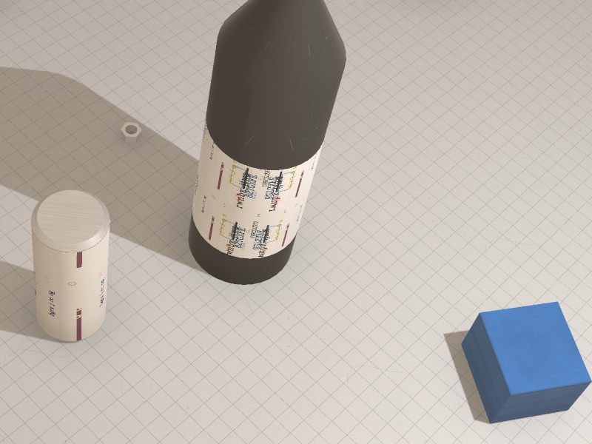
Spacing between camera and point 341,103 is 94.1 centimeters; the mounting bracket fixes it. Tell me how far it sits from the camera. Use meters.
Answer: 0.941 m
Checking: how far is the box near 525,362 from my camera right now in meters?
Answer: 0.766 m
